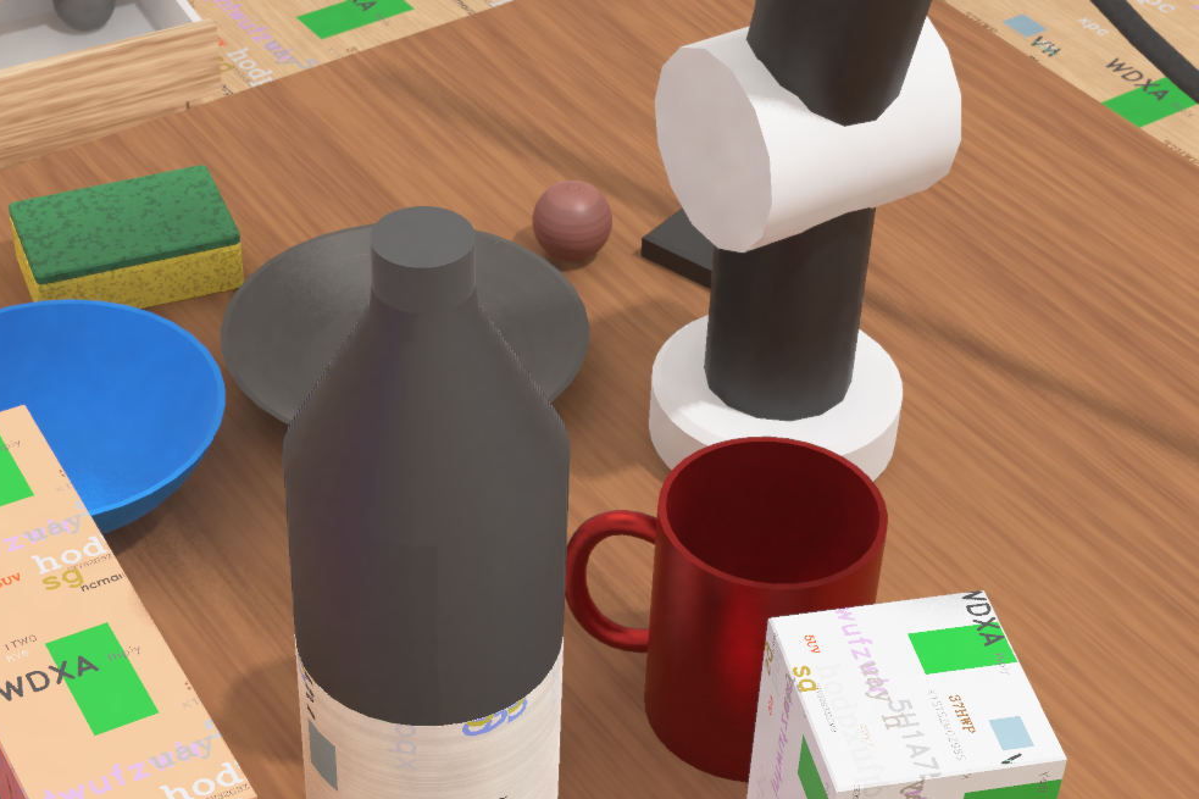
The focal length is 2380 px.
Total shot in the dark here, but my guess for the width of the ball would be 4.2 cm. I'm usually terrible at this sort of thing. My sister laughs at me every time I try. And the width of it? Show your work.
Depth ≈ 116.8 cm
Opposite edges: (532, 220), (611, 220)
Apparent span = 611 − 532 = 79 px
True span = depth × apparent span ÷ focal length = 116.8 × 79 ÷ 2380 = 3.9 cm
